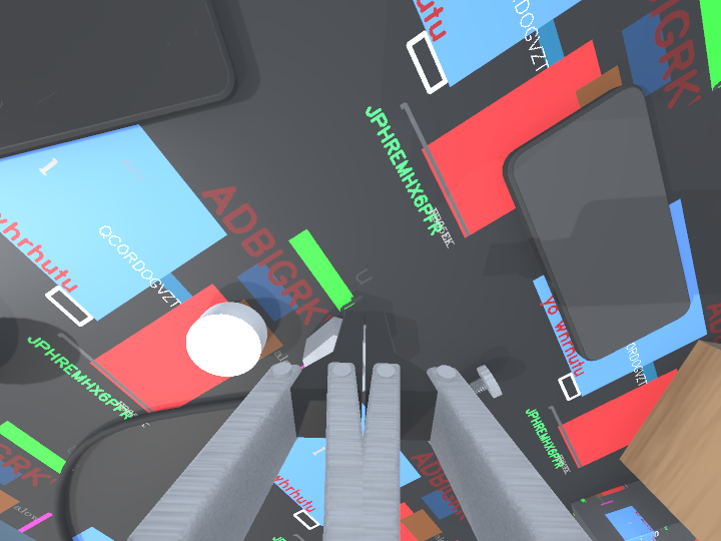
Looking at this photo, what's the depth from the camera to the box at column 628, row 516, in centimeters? 22.1cm
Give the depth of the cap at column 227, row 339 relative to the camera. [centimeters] 15.1cm
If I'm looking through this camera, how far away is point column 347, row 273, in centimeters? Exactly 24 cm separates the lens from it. 24cm
